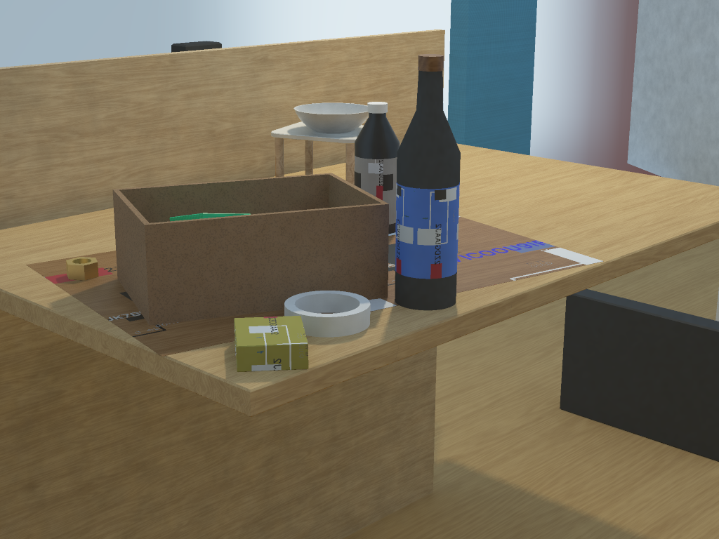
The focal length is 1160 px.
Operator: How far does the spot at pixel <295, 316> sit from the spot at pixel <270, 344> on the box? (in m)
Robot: 0.09 m
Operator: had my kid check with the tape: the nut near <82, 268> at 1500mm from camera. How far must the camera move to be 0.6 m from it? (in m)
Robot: 0.9 m
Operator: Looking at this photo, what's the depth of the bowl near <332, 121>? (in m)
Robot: 1.95 m
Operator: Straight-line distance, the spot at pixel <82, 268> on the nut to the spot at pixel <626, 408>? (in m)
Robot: 1.95 m
